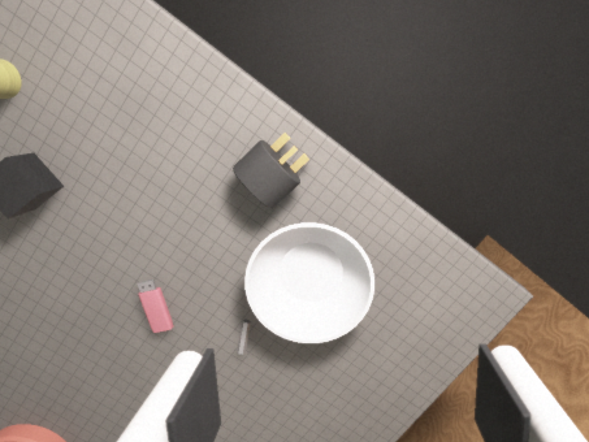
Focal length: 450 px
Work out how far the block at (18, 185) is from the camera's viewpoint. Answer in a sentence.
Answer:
It's about 14.4 inches away.
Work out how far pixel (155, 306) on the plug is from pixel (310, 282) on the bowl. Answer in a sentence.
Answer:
I get 5.4 inches.
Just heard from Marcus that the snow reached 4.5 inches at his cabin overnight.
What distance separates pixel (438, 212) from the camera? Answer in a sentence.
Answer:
I'd say 42.1 inches.
